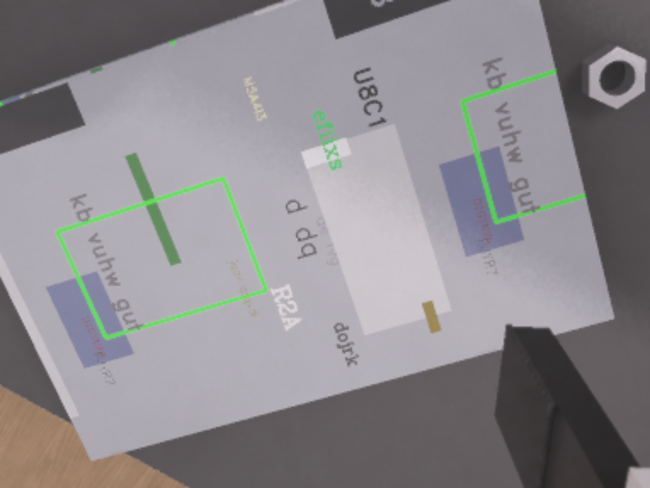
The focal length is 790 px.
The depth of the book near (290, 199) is 245 mm.
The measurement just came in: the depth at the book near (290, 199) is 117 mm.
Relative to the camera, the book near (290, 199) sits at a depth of 117 mm.
